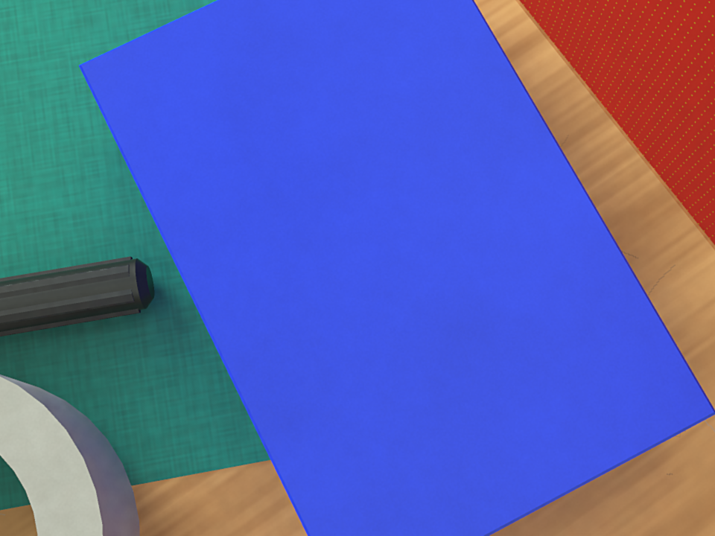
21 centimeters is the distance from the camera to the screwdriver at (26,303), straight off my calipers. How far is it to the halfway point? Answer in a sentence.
Going by the figure you gave, it's 10.5 centimeters.

